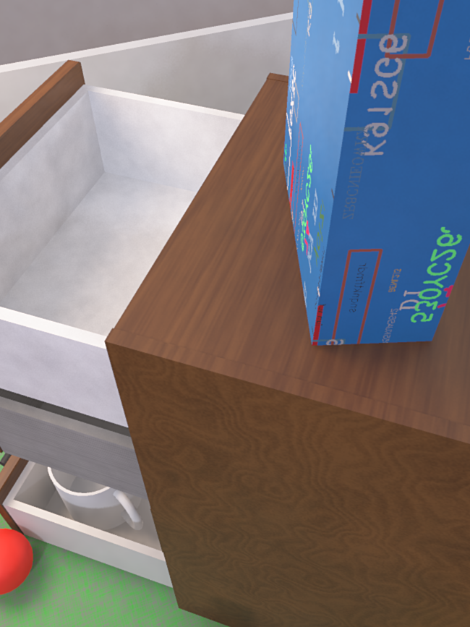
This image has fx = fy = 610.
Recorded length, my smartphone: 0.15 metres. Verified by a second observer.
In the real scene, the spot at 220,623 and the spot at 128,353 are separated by 0.47 metres, point to point.
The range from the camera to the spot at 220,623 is 0.65 metres.
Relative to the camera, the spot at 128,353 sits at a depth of 0.3 metres.
